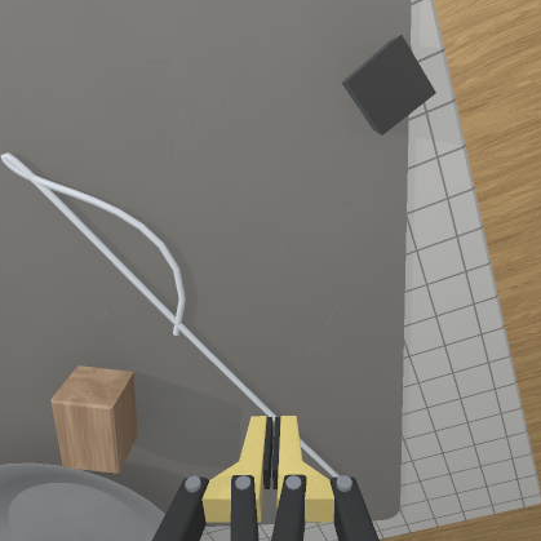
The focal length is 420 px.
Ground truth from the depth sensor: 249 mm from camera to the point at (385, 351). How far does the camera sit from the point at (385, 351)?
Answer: 249 mm
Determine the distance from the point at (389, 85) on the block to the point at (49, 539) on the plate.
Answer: 406 mm
